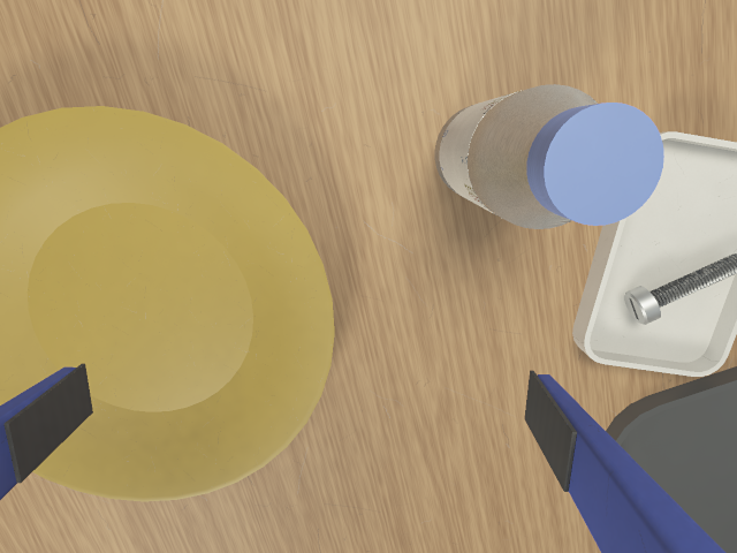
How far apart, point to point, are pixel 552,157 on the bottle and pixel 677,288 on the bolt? Roughly 17.3 cm.
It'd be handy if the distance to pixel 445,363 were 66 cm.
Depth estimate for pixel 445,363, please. Looks like 27.4 cm.
